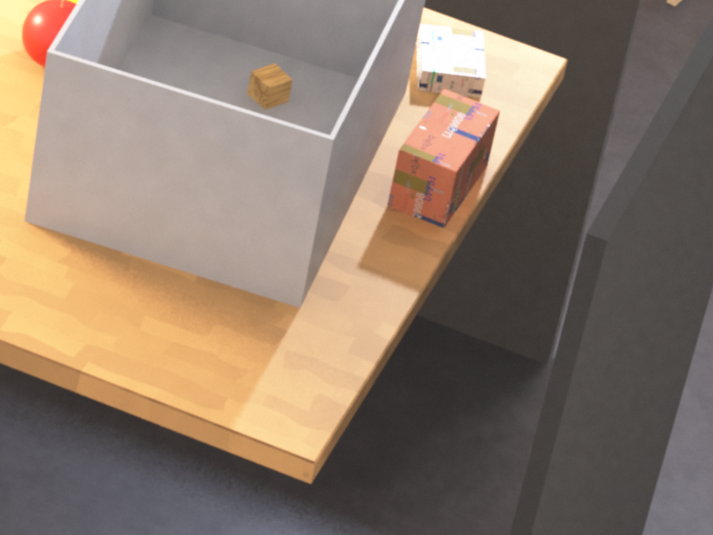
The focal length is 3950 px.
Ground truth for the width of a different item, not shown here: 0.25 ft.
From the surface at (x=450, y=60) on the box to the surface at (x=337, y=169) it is 1.3 ft.
